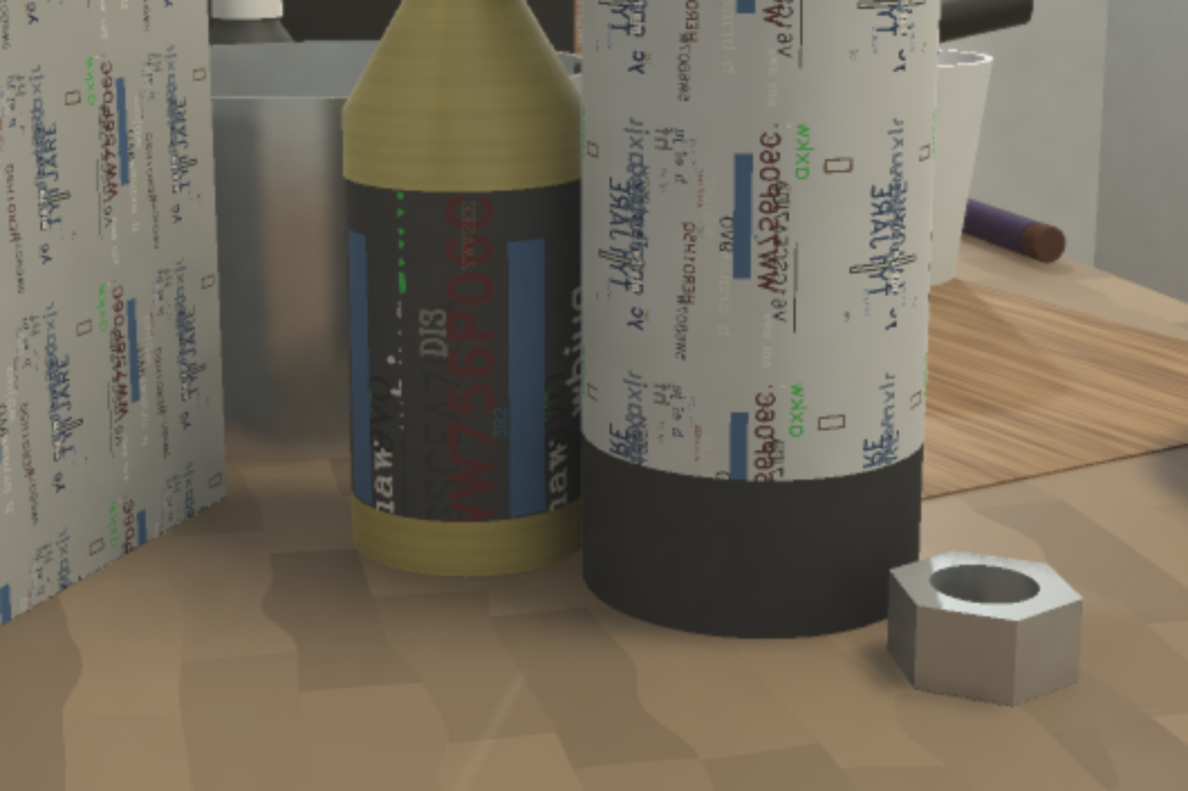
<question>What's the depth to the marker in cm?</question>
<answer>90.5 cm</answer>
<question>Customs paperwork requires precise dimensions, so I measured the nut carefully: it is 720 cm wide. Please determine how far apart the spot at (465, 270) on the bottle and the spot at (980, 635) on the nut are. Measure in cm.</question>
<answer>15.4 cm</answer>
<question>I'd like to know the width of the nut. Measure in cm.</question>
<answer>It looks closer to 4.2 cm, so I'd double-check that 720 cm.</answer>
